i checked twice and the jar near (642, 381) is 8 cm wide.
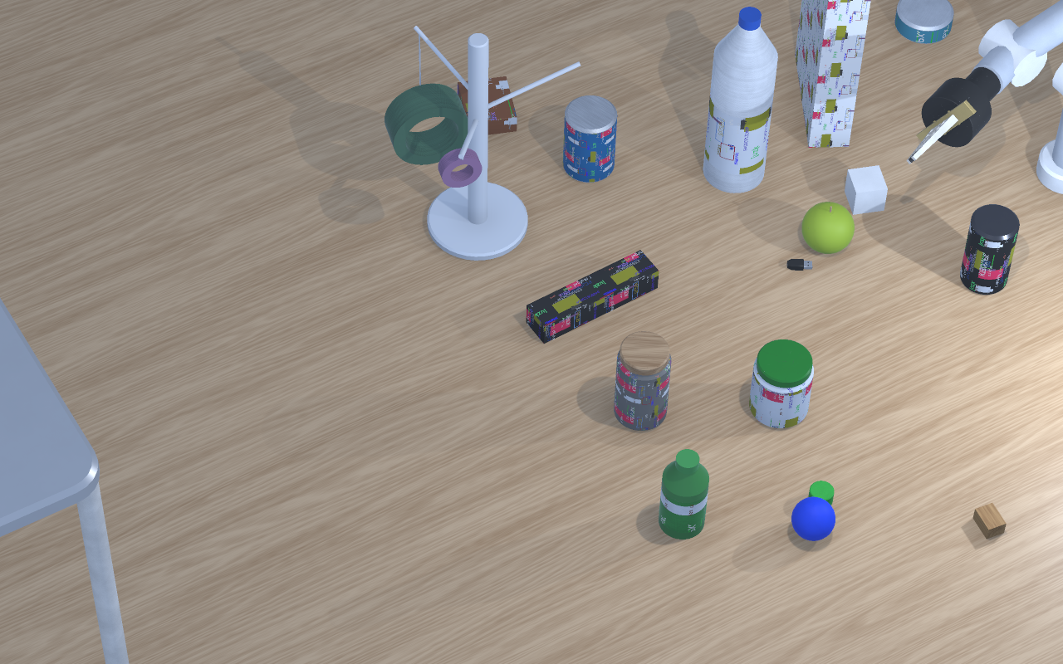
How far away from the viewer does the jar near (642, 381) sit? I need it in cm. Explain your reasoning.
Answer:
Physical span ≈ 8.0 cm (your figure)
Endpoints: (615, 379), (668, 382)
Span in pixels = √((668 - 615)² + (382 - 379)²) = 53 px
Focal length ≈ 2870 px
Distance = focal length · physical span / span in pixels = 2870 · 8.0 / 53 = 433.2 cm
